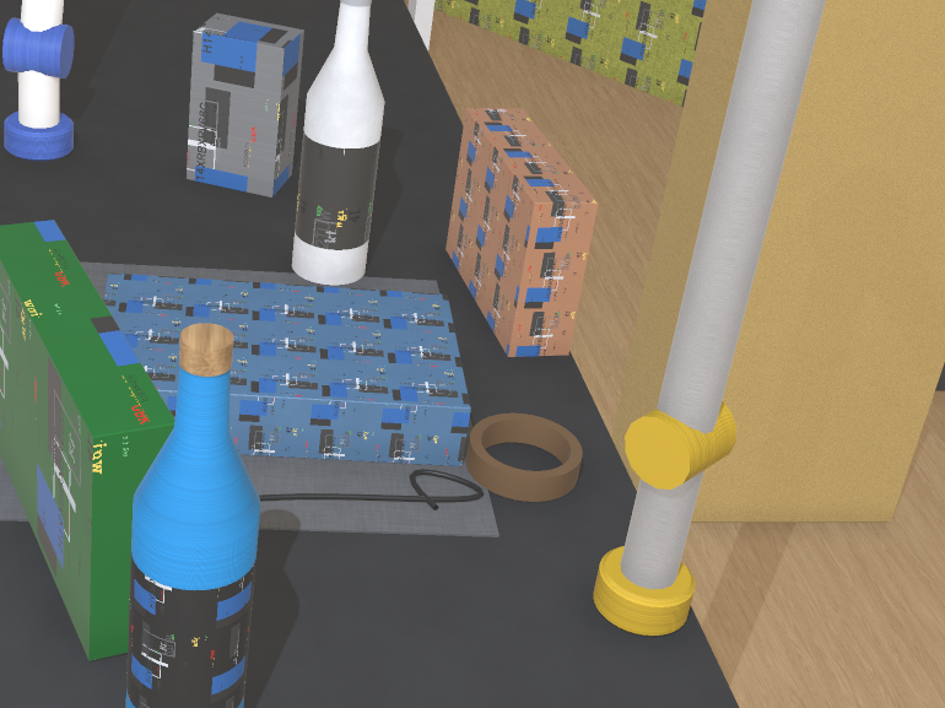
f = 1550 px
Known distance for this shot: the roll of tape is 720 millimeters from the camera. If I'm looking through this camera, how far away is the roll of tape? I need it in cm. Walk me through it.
Depth ≈ 72.0 cm (from the question)
No estimate is needed, so the answer is 72.0 cm.
